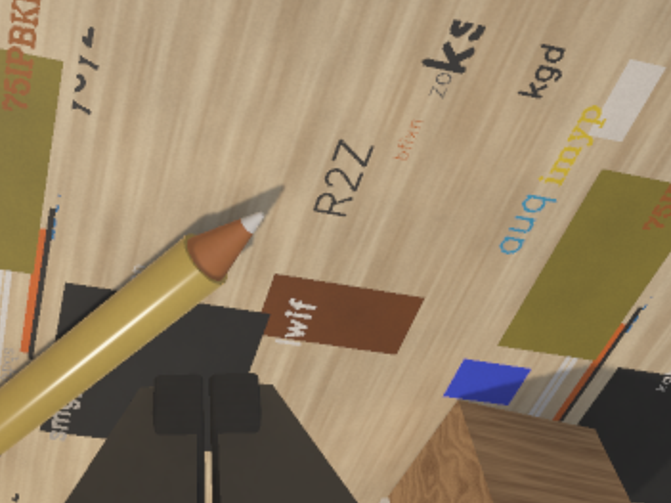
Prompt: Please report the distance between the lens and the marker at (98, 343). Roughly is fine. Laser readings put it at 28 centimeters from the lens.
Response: 28 centimeters

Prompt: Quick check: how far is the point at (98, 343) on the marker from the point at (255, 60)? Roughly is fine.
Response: 11 centimeters

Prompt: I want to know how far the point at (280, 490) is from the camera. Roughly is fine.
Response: 11 centimeters

